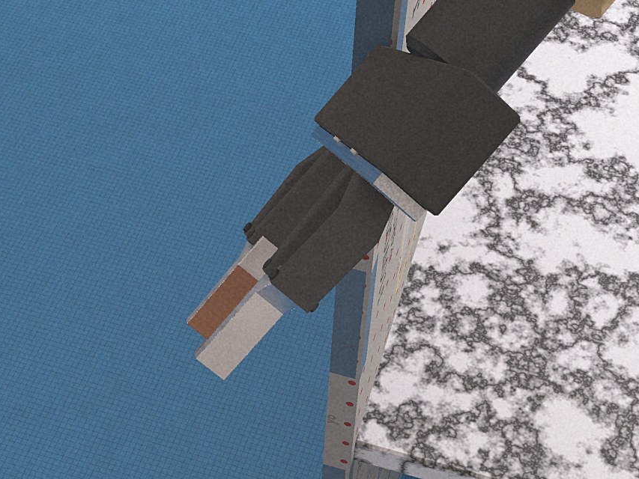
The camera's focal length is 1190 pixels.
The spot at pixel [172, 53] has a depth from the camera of 237 centimeters.
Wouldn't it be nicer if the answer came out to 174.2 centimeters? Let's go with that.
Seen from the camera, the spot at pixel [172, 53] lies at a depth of 237 centimeters.
